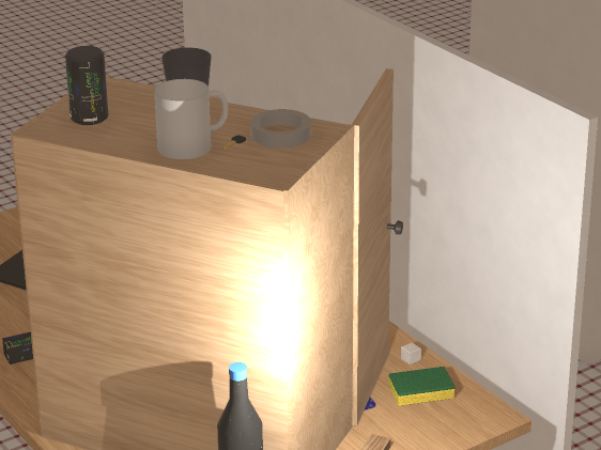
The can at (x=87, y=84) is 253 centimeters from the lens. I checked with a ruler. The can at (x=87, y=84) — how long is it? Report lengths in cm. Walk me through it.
Distance = 253.0 cm (from the question)
Opposite edges: (84, 46), (89, 125)
Size in the image = √((89 - 84)² + (125 - 46)²) = 79 px
Focal length ≈ 1640 px
True size = distance × size in the image / focal length = 253.0 × 79 / 1640 = 12.2 cm
